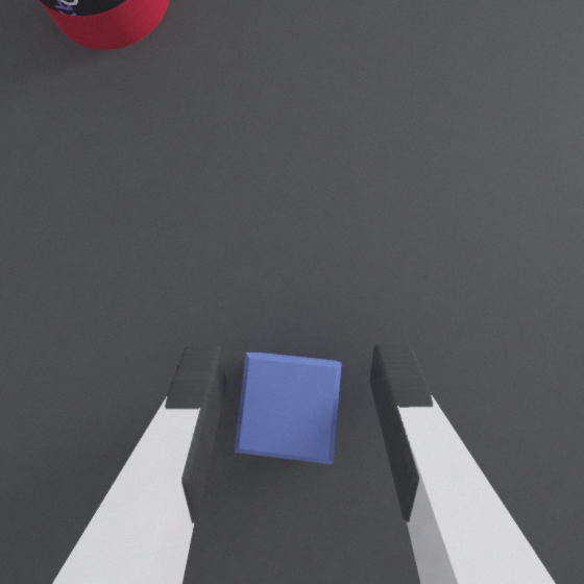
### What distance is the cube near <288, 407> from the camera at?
9.8 centimetres

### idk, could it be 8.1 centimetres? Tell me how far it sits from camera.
9.8 centimetres

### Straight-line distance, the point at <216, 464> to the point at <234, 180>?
9.2 centimetres

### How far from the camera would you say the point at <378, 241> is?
12.9 centimetres

